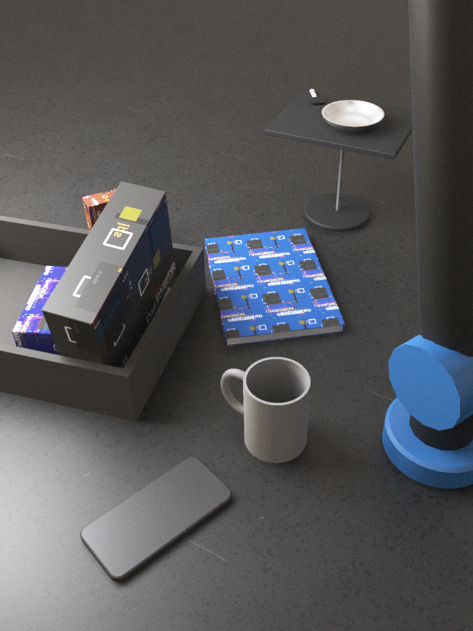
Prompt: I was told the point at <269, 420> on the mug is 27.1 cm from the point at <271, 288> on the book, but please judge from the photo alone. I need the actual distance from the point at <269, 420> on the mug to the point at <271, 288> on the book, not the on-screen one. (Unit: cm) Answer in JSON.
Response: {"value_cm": 30}

